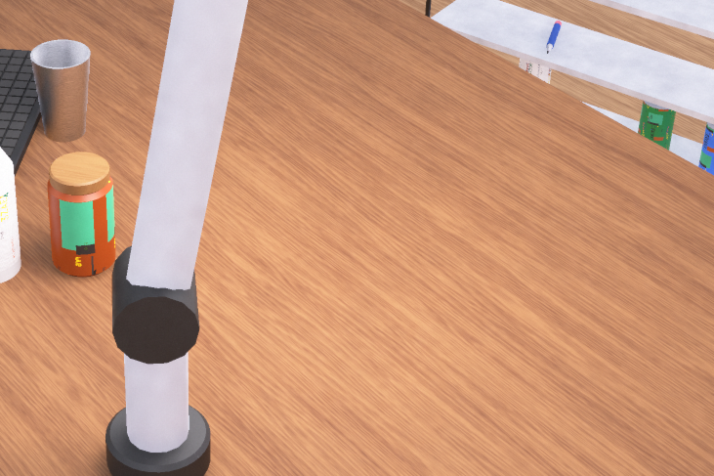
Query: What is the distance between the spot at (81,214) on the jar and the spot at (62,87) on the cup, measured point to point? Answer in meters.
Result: approx. 0.26 m
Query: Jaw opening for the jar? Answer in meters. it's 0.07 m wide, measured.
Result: 0.07 m
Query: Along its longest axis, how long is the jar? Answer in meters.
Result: approx. 0.14 m
